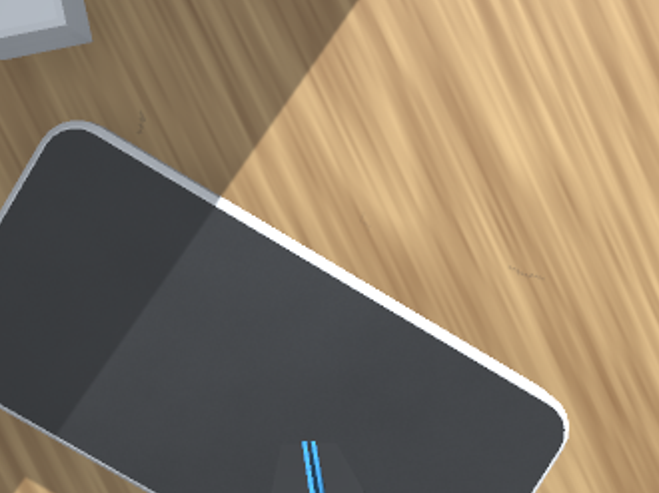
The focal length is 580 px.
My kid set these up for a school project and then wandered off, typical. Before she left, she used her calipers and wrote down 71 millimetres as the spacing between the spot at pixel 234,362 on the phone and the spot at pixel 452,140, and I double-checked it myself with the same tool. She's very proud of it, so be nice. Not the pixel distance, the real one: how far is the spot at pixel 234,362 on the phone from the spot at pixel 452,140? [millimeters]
71 millimetres
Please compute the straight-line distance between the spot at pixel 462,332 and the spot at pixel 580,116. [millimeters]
57 millimetres
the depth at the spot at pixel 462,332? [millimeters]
144 millimetres
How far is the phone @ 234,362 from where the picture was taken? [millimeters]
131 millimetres
